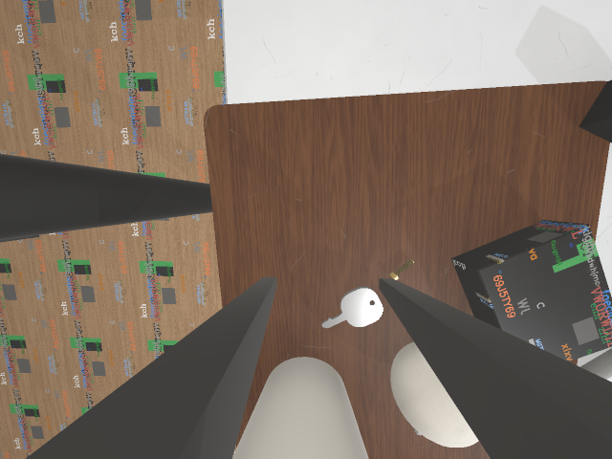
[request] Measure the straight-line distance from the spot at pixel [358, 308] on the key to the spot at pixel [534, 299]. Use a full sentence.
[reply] The vector from the spot at pixel [358, 308] on the key to the spot at pixel [534, 299] has a length of 10.1cm.
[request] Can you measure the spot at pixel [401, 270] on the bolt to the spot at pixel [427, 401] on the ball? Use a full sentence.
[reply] From the spot at pixel [401, 270] on the bolt to the spot at pixel [427, 401] on the ball it is 7.2cm.
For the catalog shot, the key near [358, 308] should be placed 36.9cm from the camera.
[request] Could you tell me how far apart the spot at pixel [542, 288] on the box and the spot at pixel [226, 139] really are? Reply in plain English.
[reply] Straight-line distance, the spot at pixel [542, 288] on the box to the spot at pixel [226, 139]: 21.4cm.
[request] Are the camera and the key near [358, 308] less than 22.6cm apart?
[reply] Yes.
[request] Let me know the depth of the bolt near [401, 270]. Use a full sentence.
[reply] Measured from the camera, the bolt near [401, 270] is 14.7cm away.
